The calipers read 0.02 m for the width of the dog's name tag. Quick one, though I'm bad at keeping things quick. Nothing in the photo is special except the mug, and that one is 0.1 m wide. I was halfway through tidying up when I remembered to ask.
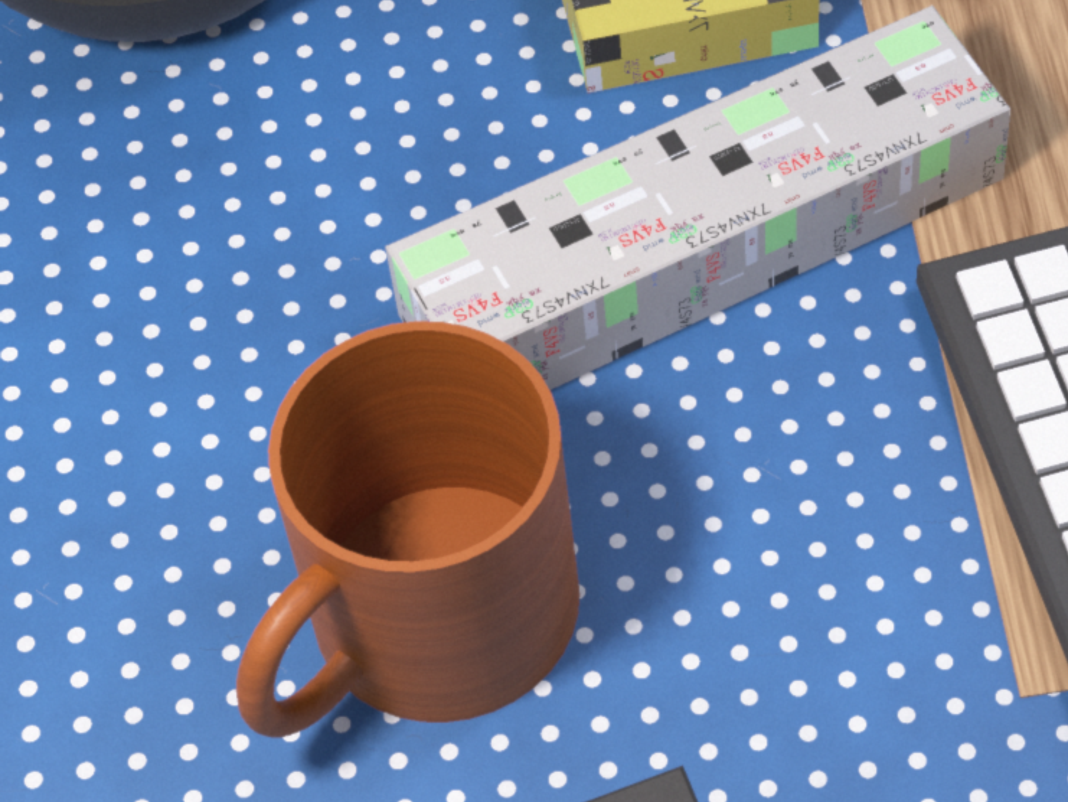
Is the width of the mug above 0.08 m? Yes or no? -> yes
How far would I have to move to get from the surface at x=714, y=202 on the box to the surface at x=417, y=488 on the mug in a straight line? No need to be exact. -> approx. 0.16 m
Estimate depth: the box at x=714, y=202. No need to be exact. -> approx. 1.2 m
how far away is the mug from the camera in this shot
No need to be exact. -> approx. 1.18 m
